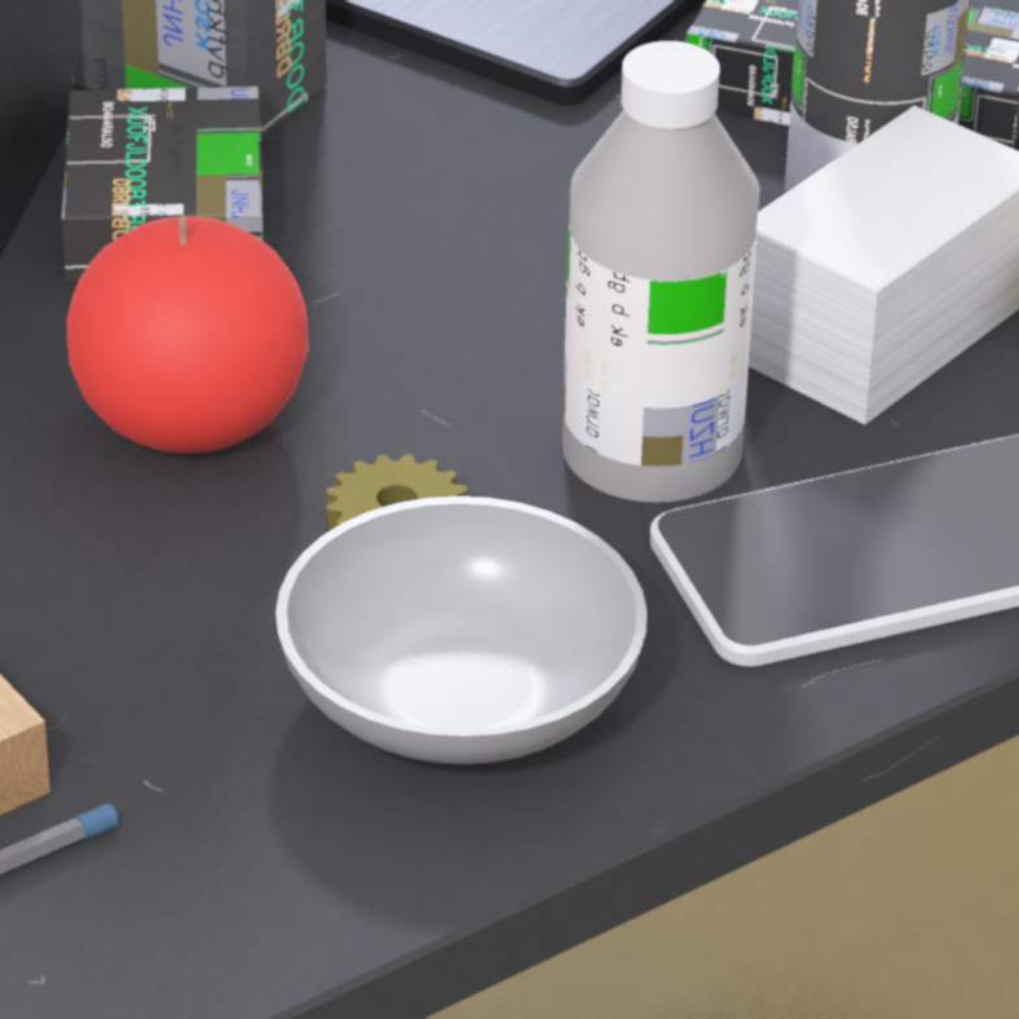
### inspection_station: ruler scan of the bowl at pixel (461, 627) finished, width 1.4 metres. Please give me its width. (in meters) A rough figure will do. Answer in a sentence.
Roughly 0.1 metres. The 1.4 metres figure must have the wrong number or unit.

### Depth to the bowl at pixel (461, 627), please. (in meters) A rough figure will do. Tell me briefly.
Estimated at 1.2 metres.

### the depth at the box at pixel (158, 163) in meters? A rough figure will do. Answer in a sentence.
It's about 1.4 metres away.

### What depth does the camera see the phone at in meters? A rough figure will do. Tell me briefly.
1.3 metres, roughly.

